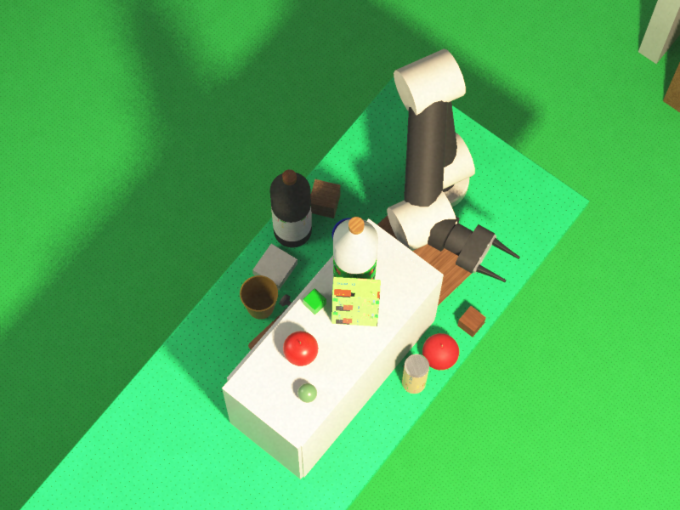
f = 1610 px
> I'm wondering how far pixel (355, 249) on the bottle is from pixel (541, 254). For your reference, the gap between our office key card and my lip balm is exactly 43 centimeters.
I'd say 72 centimeters.
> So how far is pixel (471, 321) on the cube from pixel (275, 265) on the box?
Looks like 46 centimeters.
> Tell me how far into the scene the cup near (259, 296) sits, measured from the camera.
Its depth is about 364 centimeters.
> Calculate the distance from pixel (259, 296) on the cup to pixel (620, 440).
Close to 111 centimeters.
